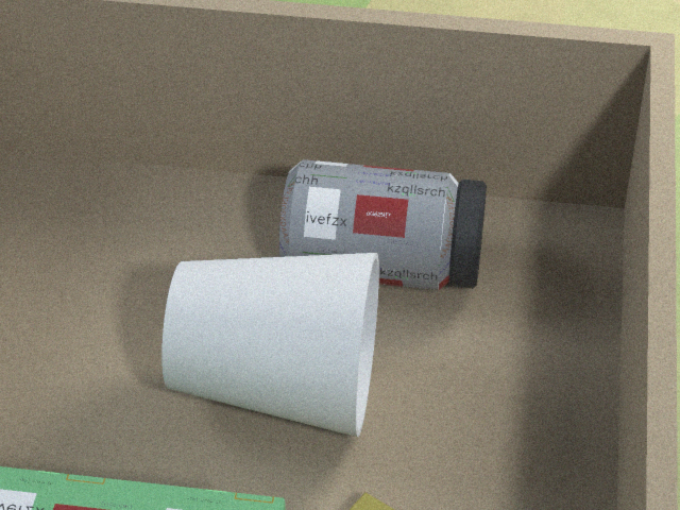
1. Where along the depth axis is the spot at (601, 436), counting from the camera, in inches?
The camera is 33.5 in from the spot at (601, 436).
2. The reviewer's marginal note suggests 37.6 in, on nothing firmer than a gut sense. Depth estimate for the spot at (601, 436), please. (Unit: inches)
Its depth is about 33.5 in.
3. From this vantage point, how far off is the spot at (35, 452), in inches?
33.2 in from the camera.
